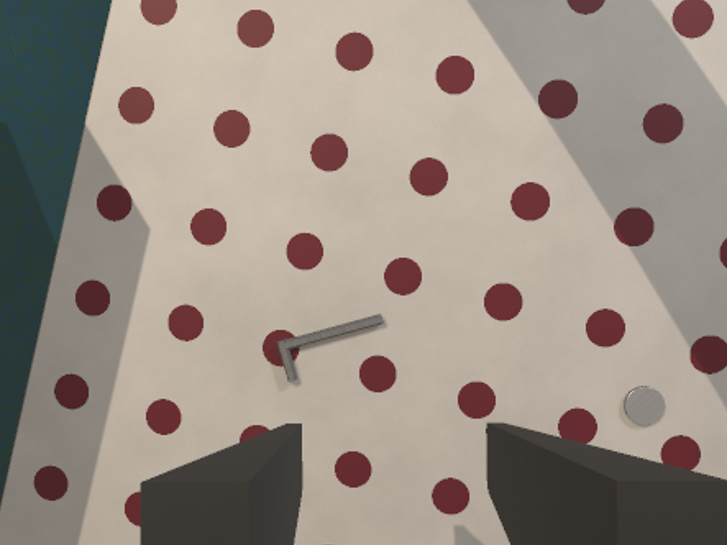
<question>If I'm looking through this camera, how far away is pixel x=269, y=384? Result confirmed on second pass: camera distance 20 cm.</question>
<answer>20 cm</answer>
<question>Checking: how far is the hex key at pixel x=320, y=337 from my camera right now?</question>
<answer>approx. 19 cm</answer>
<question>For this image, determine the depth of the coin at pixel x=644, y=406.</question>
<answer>approx. 20 cm</answer>
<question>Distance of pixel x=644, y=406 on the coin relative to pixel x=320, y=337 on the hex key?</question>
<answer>approx. 14 cm</answer>
